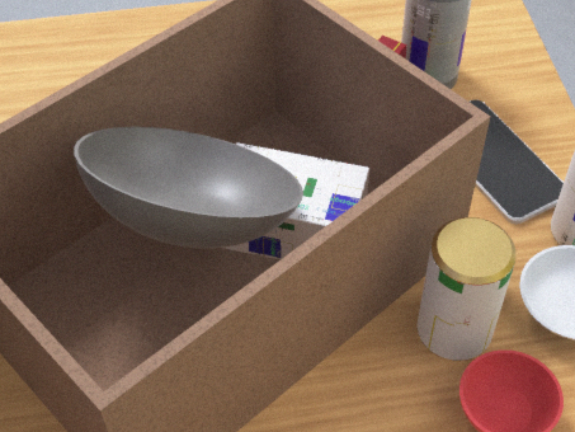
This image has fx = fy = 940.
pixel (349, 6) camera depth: 110.2 centimeters
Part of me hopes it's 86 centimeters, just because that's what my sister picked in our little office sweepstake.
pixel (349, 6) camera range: 110.2 centimeters
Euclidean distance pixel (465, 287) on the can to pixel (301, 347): 14.1 centimeters
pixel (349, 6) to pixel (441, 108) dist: 36.6 centimeters
